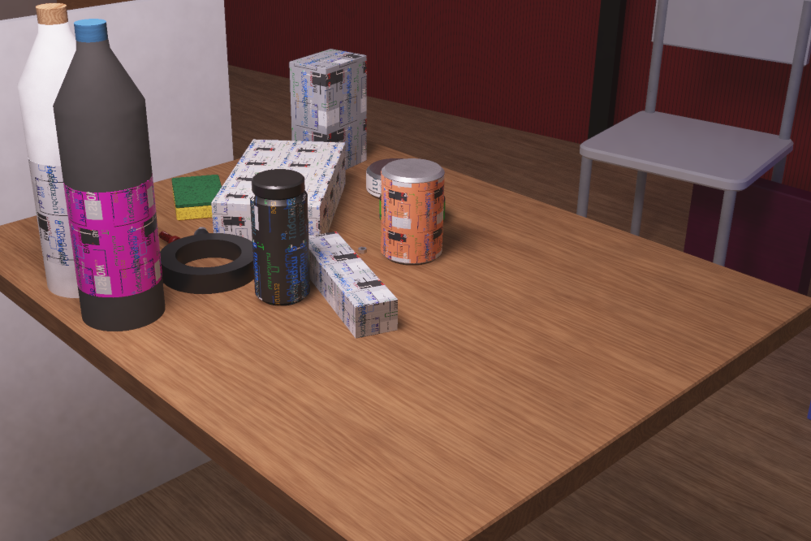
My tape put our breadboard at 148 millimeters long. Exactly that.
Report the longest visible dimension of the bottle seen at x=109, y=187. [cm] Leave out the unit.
31.7
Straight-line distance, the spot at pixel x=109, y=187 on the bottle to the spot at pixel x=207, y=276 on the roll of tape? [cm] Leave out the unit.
17.8
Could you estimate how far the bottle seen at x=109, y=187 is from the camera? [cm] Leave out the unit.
97.5
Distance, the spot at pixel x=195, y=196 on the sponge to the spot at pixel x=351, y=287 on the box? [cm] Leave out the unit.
35.7
